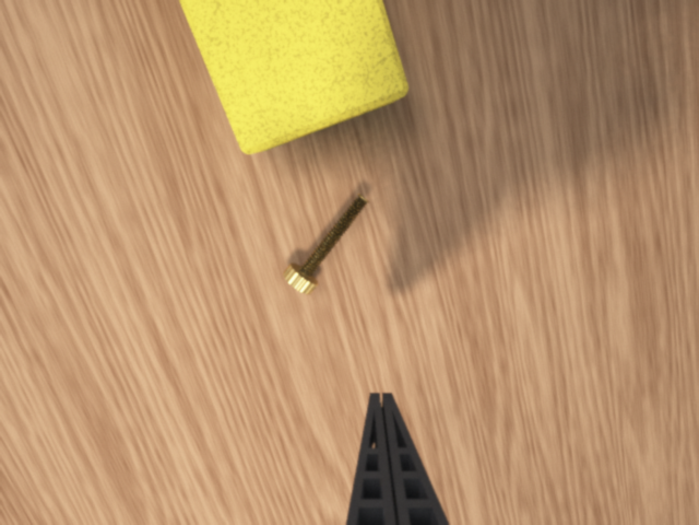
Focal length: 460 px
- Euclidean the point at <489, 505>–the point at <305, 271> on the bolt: 15.7 cm
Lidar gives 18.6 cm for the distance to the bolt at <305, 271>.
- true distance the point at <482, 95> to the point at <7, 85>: 18.1 cm
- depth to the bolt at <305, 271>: 18.6 cm
